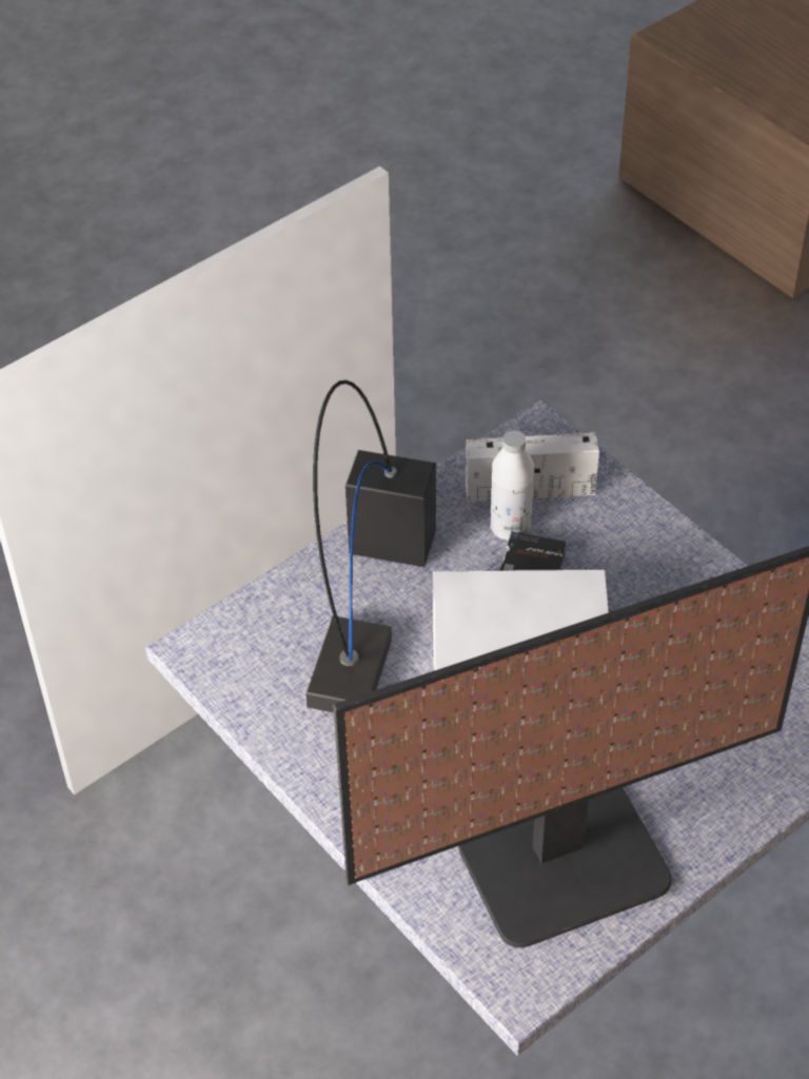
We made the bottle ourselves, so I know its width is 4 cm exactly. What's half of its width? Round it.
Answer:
2 cm.
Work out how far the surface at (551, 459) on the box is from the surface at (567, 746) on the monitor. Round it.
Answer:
47 cm.
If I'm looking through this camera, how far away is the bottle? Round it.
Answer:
190 cm.
